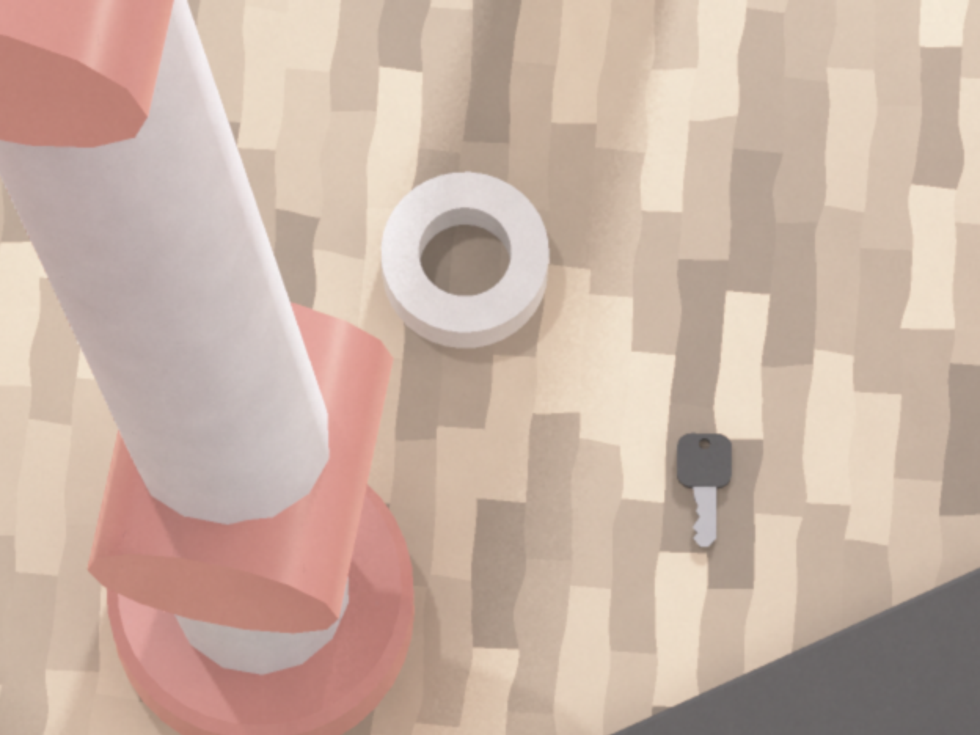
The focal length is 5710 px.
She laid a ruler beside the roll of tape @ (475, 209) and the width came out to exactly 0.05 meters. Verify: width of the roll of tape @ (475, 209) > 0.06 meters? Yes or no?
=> No.
